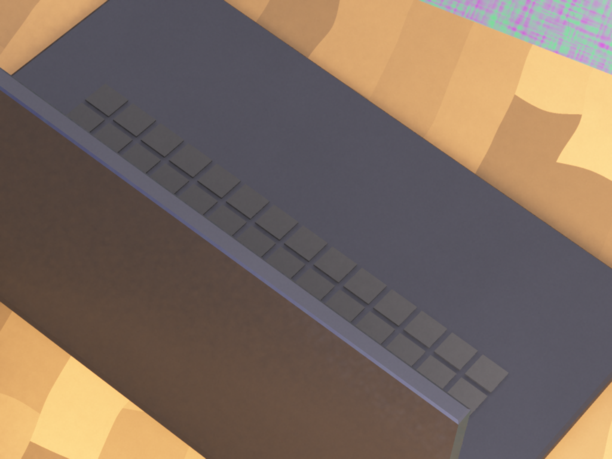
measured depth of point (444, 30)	127 centimeters
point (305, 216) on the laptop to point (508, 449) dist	16 centimeters
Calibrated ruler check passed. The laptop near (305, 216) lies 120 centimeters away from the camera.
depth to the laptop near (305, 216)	120 centimeters
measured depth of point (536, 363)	117 centimeters
